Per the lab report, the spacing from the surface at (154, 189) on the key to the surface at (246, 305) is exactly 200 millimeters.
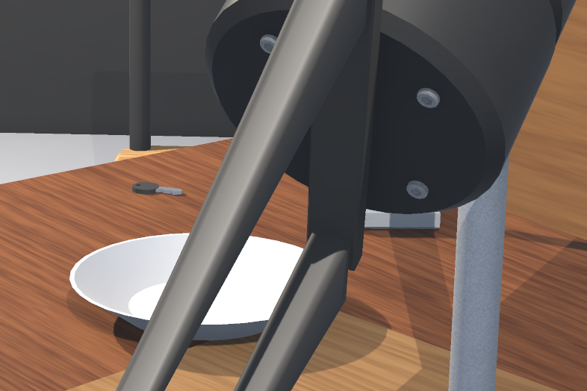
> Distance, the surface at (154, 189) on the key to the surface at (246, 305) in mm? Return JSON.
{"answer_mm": 200}
